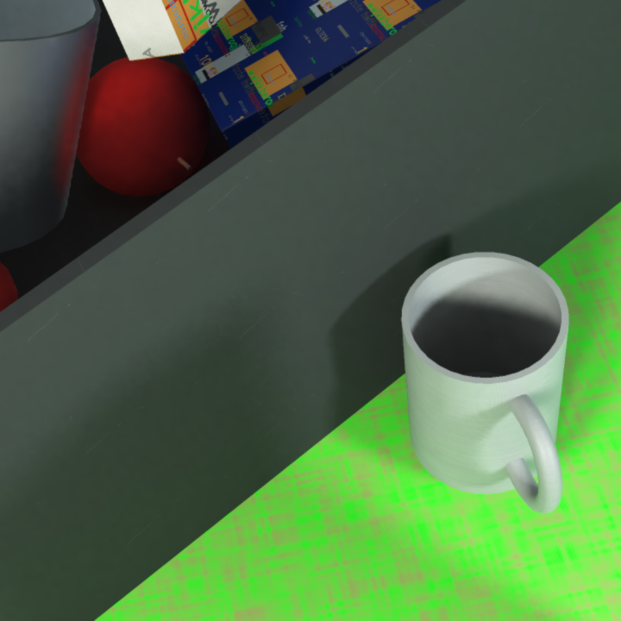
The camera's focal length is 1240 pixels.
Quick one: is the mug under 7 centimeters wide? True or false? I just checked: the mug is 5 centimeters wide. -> true
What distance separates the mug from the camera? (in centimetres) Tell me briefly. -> 45 centimeters.
